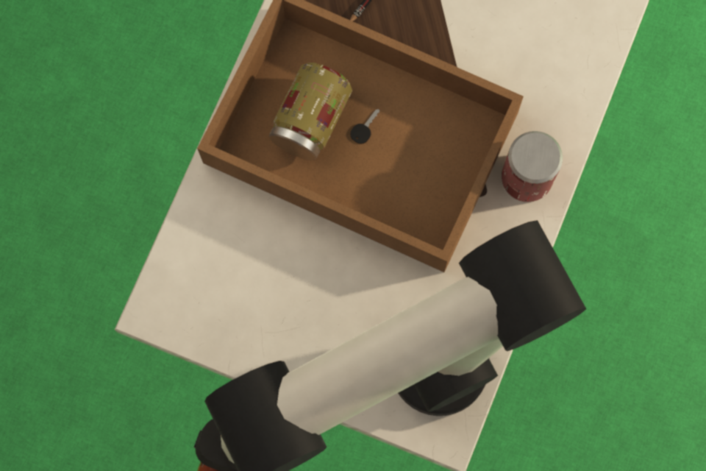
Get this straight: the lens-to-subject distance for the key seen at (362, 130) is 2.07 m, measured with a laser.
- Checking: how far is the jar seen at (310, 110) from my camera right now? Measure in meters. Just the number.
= 2
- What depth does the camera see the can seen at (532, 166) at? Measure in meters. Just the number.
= 1.95
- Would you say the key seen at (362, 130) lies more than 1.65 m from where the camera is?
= yes
